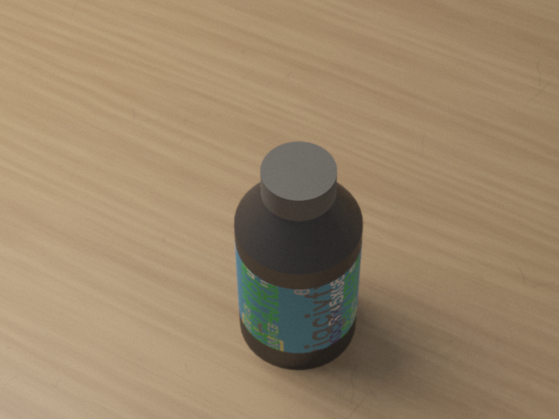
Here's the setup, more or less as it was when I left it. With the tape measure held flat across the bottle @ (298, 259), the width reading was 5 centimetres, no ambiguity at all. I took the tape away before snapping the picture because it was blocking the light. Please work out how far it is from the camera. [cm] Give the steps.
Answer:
True size = 5.0 cm (your figure)
Edge pixels: (235, 256), (360, 256)
Size in pixels = 360 - 235 = 125 px
Focal length ≈ 1240 px
Distance from the camera = focal length × true size / size in pixels = 1240 × 5.0 / 125 = 49.6 cm
